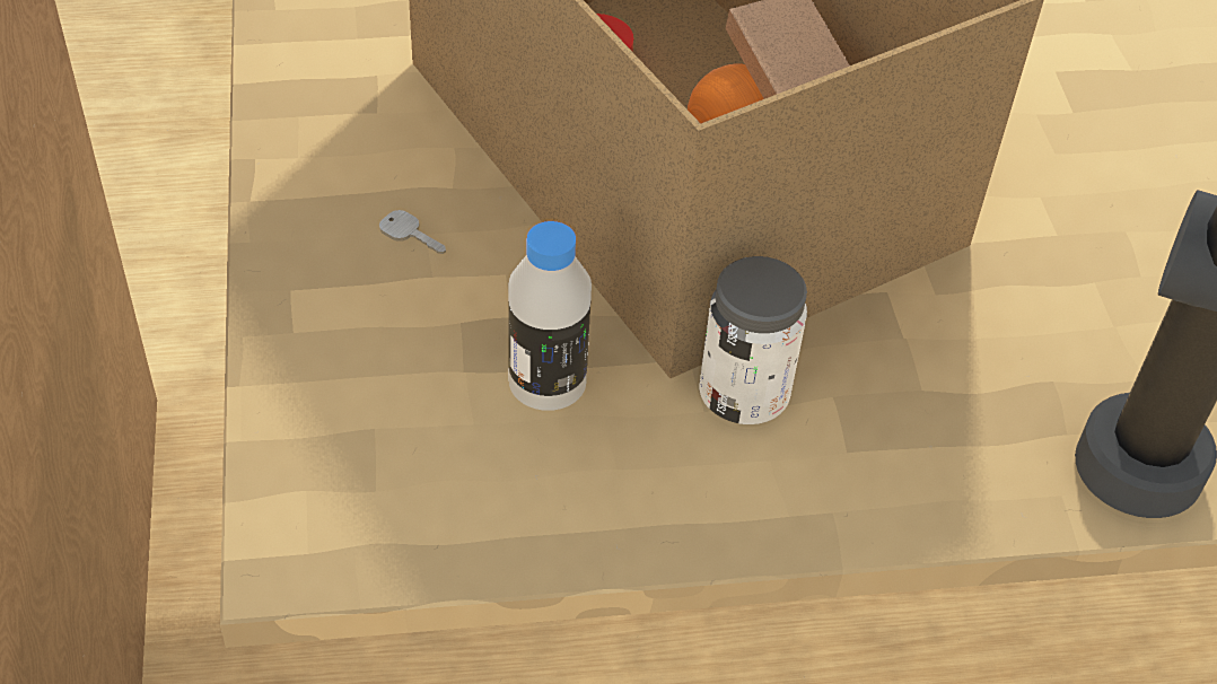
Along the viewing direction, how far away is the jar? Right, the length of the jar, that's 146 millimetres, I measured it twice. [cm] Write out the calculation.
True span ≈ 14.6 cm (given)
Edges: (735, 422), (768, 257)
Apparent span = √((768 − 735)² + (422 − 257)²) = 168 px
Focal length ≈ 1670 px
Depth = focal length × true span ÷ apparent span = 1670 × 14.6 ÷ 168 = 145.1 cm
